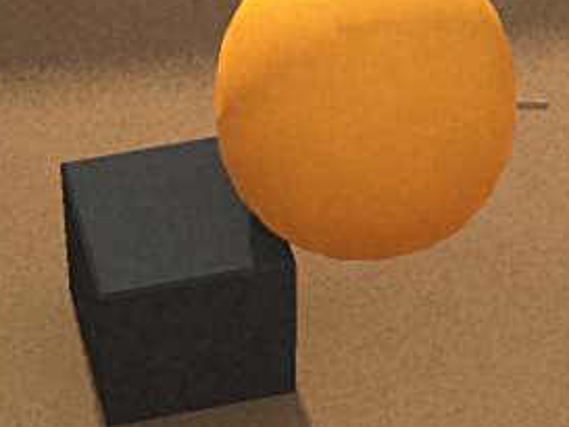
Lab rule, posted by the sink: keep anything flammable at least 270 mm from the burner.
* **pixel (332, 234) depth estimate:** 717 mm
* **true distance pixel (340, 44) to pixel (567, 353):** 133 mm
